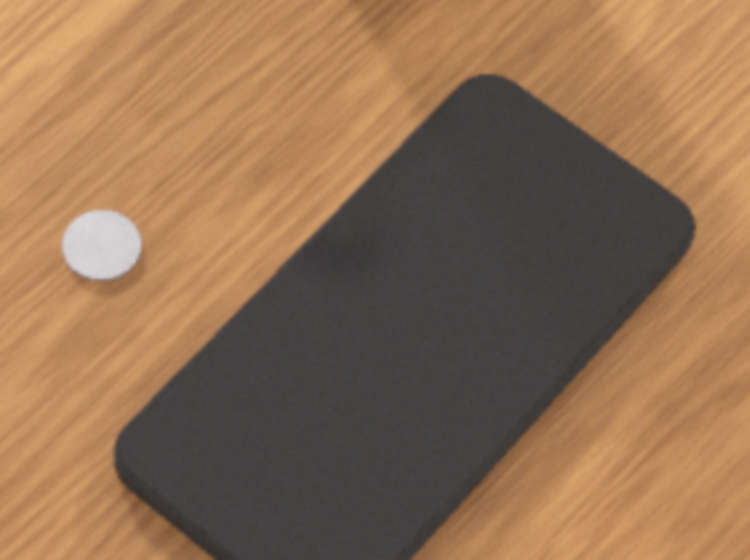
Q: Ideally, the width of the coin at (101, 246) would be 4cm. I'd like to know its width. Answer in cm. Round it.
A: 2
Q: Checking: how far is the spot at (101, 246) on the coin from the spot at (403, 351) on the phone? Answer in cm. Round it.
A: 9
